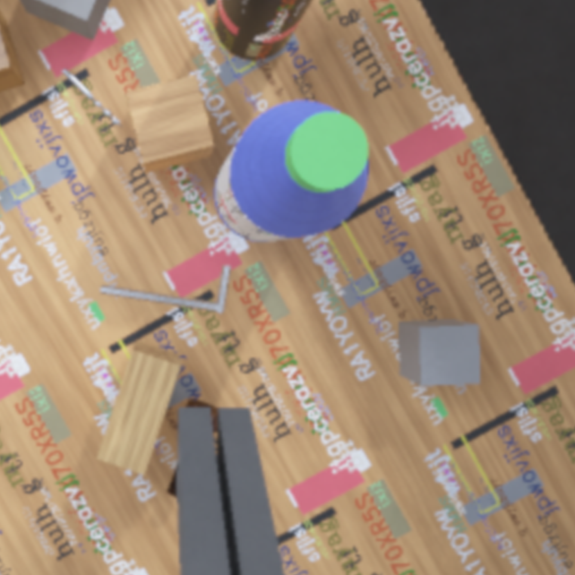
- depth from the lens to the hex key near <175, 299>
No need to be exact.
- Approx. 42 cm.
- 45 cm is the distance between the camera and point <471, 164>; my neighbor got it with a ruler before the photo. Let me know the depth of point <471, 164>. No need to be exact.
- 45 cm.
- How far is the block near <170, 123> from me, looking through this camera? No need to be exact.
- Approx. 37 cm.
